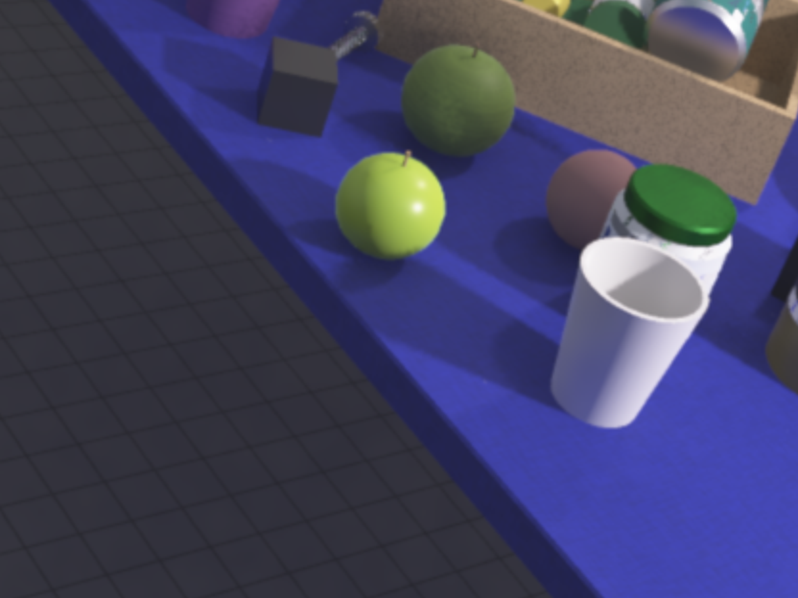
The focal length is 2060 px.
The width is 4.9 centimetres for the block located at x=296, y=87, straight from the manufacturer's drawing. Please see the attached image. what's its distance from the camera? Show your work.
True span ≈ 4.9 cm (as stated)
Edges: (262, 79), (333, 95)
Span in pixels = √((333 − 262)² + (95 − 79)²) = 73 px
Distance from the camera = focal length × true span ÷ span in pixels = 2060 × 4.9 ÷ 73 = 138.3 cm
